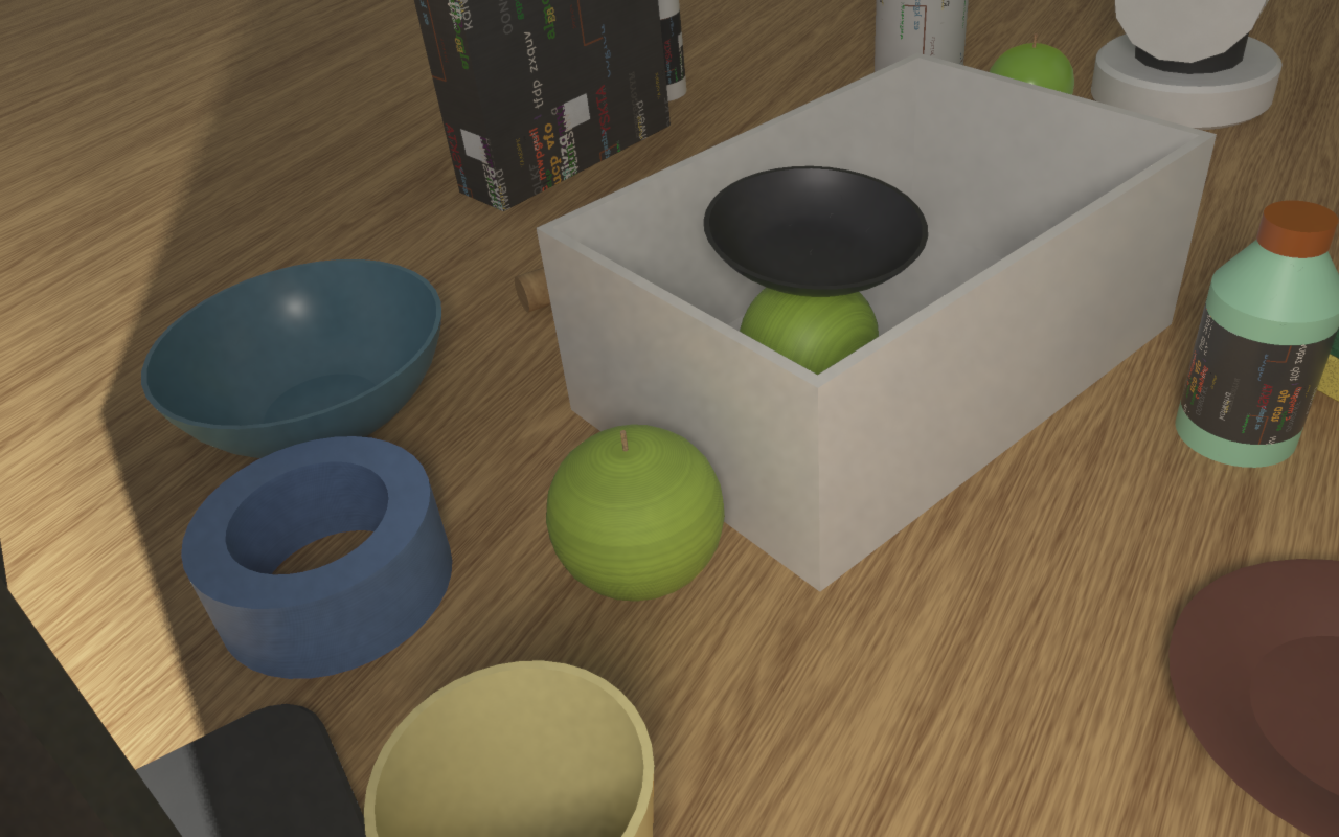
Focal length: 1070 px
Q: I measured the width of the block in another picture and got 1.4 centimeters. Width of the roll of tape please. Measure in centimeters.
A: 10.9 centimeters, roughly.
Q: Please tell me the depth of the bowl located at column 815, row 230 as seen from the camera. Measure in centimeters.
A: Close to 59 centimeters.
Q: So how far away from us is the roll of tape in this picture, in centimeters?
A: I'd say 46.5 centimeters.
